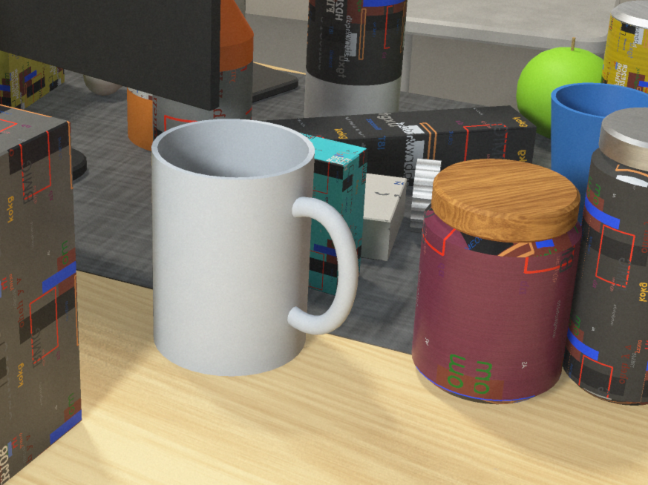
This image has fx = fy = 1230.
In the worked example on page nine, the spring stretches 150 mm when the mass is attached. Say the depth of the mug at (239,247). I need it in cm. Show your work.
Actual span ≈ 10.6 cm
Endpoints: (152, 248), (355, 246)
Span in the image = √((355 − 152)² + (248 − 246)²) = 203 px
Depth = focal length × actual span / span in the image = 1230 × 10.6 / 203 = 64.2 cm
